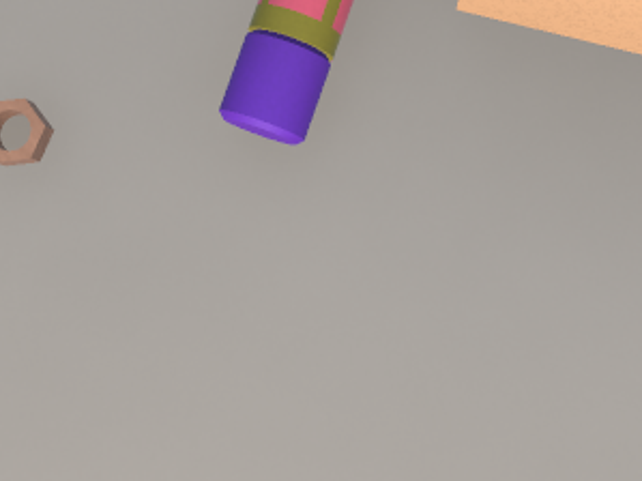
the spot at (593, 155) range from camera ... 7.3 in
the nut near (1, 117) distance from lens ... 7.4 in
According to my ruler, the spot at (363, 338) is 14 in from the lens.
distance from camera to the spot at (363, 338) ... 14 in
